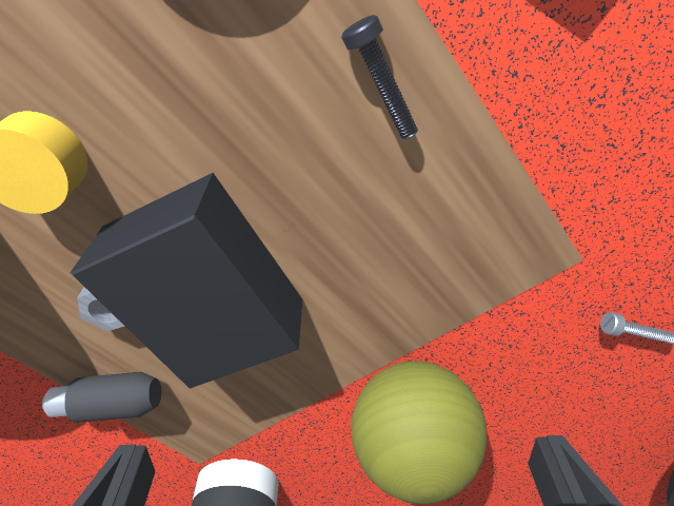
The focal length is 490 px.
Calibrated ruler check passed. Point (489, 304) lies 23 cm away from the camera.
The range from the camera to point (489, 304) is 23 cm.
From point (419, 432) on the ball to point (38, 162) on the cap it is 18 cm.
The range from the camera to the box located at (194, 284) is 18 cm.
